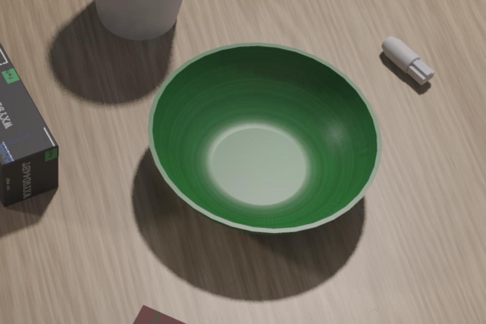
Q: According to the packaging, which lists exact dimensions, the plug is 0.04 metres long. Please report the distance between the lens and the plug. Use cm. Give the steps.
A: Real size = 4.0 cm (your figure)
Opposite edges: (384, 40), (429, 79)
Size in the image = √((429 − 384)² + (79 − 40)²) = 60 px
Focal length ≈ 1390 px
Depth = focal length × real size / size in the image = 1390 × 4.0 / 60 = 92.7 cm
